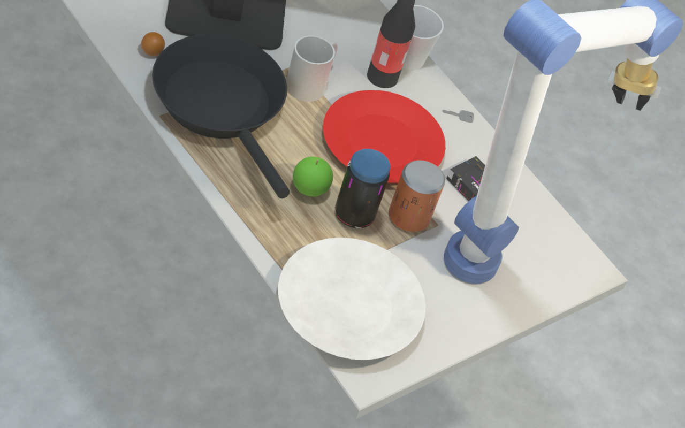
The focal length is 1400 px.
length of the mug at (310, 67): 0.12 m
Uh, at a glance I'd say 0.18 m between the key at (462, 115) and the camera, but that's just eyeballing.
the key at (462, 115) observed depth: 2.61 m
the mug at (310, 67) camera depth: 2.49 m
